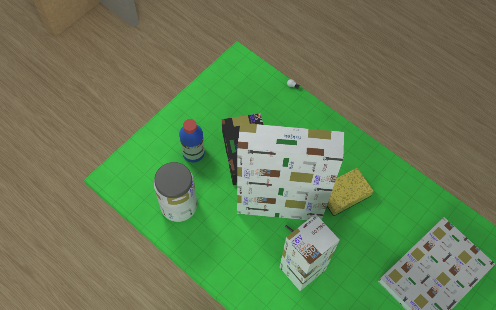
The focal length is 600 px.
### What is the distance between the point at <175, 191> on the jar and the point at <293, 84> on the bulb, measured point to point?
18.3 in

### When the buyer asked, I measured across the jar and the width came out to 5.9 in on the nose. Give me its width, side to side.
5.9 in

